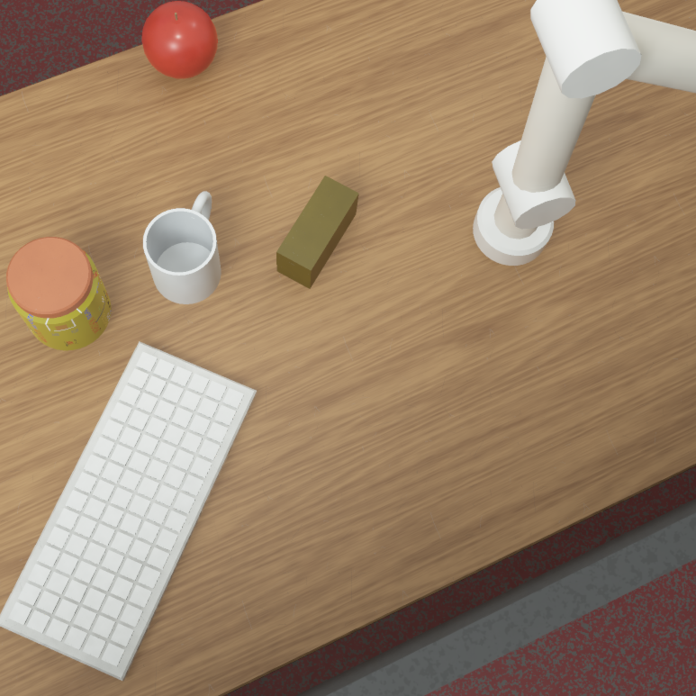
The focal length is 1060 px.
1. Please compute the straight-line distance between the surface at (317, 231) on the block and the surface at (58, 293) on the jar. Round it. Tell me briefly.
Somewhere around 26 cm.
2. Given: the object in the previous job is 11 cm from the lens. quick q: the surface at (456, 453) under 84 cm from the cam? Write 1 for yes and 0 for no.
0
